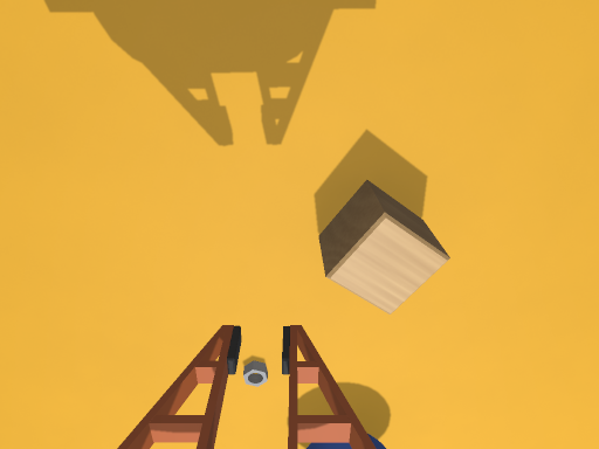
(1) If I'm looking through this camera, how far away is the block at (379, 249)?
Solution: 0.146 m
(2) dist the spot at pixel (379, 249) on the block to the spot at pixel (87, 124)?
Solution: 0.128 m
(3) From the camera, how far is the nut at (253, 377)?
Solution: 0.224 m
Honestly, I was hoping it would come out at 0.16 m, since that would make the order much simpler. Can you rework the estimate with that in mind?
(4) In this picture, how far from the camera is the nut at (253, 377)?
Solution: 0.224 m
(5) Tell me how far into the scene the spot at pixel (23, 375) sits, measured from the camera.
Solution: 0.219 m
